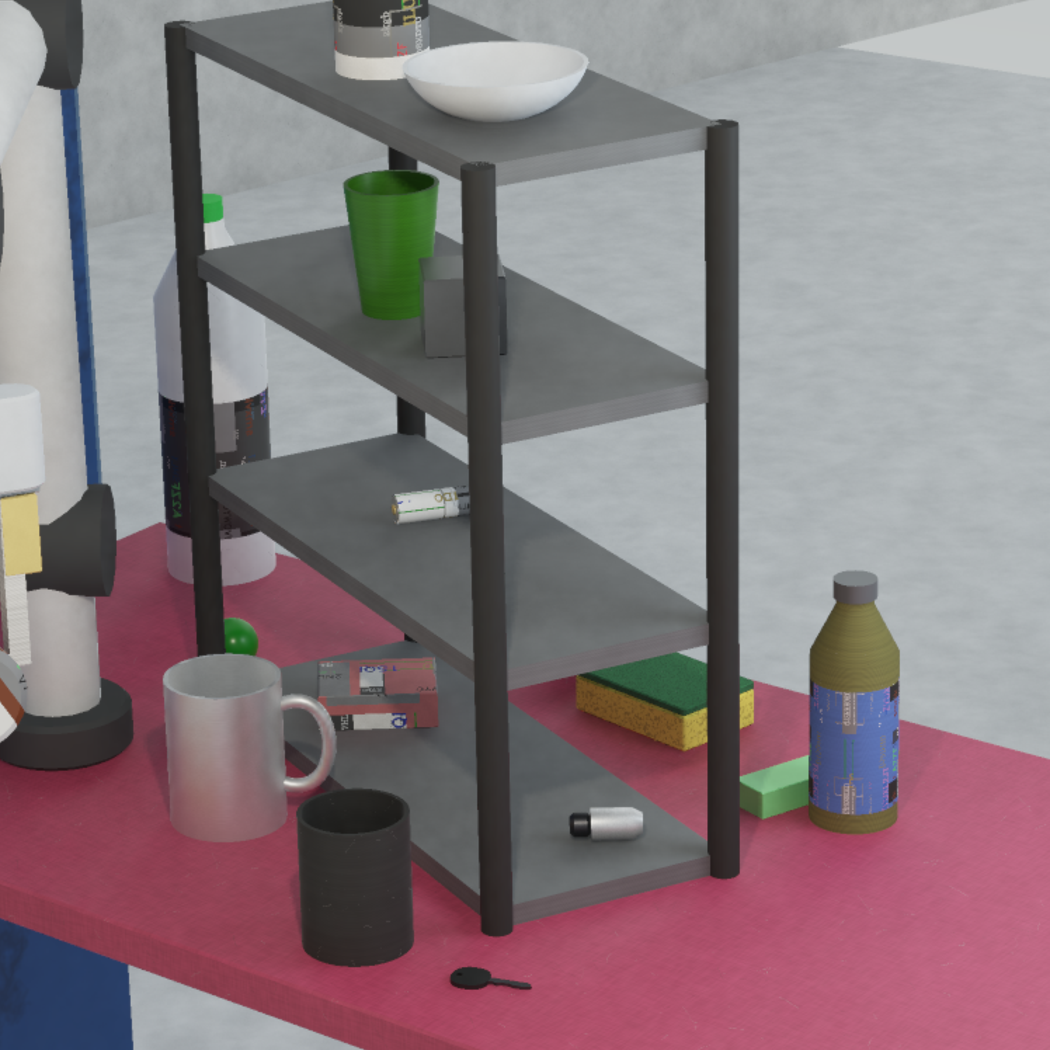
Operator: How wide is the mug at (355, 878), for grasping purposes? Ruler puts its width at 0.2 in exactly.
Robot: About 0.2 ft, going by the photo. Is 0.2 in a typo?
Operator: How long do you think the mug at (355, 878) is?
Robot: 0.4 ft.
